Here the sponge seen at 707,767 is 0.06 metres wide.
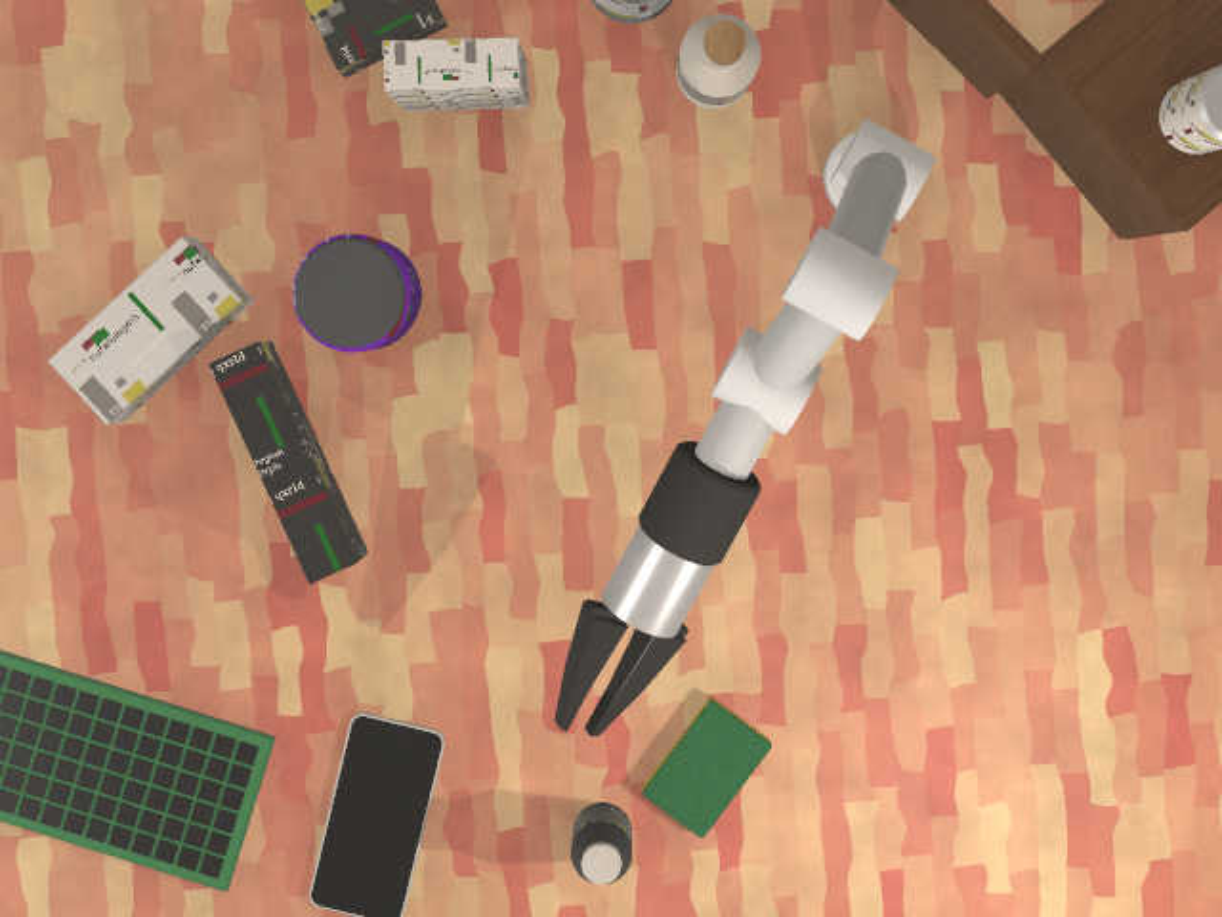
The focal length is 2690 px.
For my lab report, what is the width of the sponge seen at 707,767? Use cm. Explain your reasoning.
Real span = 6.0 cm (from the question)
There's nothing to calculate: the width is 6.0 cm.
